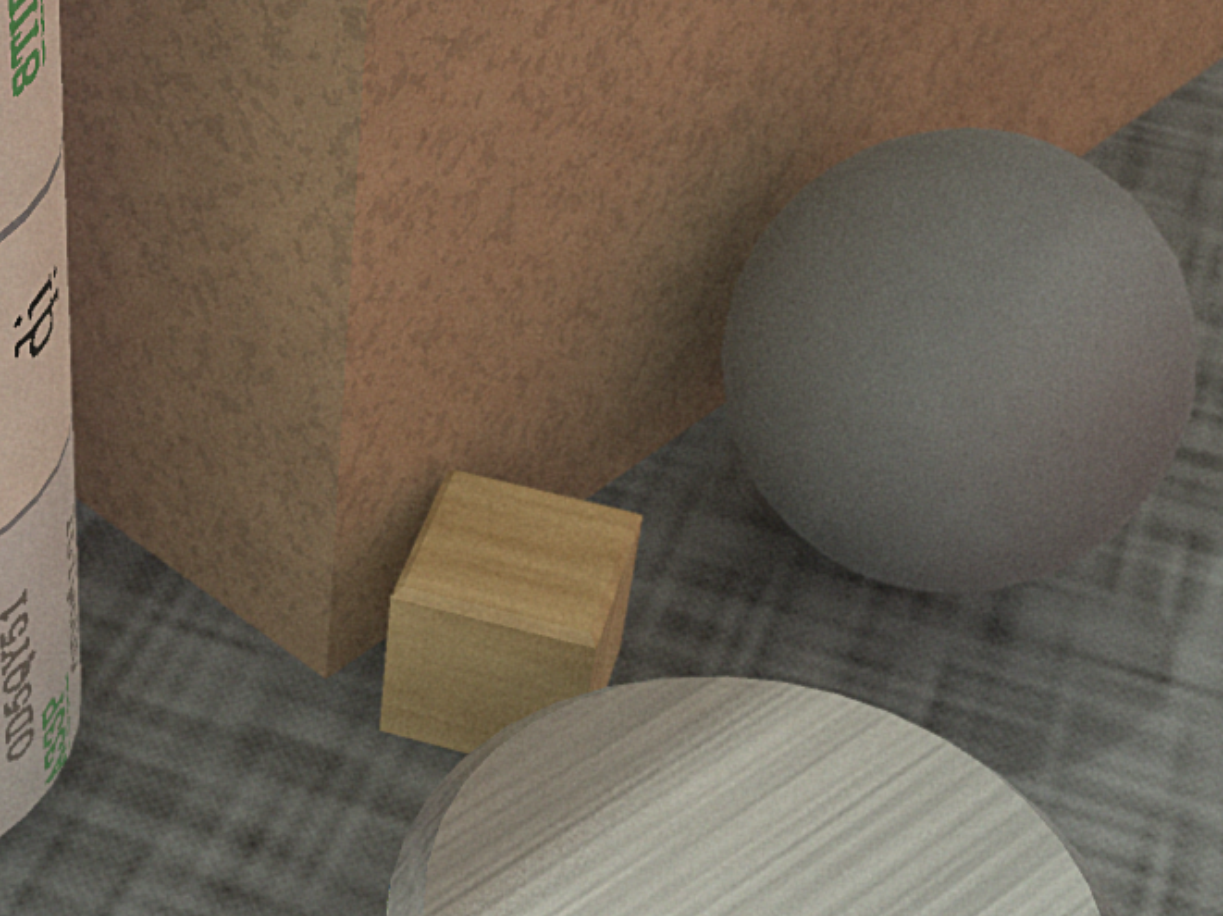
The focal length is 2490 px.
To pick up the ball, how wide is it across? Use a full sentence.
The ball measures 2.5 in across.
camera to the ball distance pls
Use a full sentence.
In camera coordinates, the ball has a depth of 12.9 in.
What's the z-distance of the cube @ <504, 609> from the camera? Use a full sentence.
The distance between the lens and the cube @ <504, 609> is 12.8 in.
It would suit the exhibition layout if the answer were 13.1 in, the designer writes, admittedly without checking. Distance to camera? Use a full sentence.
The range from the camera to the cube @ <504, 609> is 12.8 in.
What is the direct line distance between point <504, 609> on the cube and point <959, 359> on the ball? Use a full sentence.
Between point <504, 609> on the cube and point <959, 359> on the ball, the distance is 2.7 in.
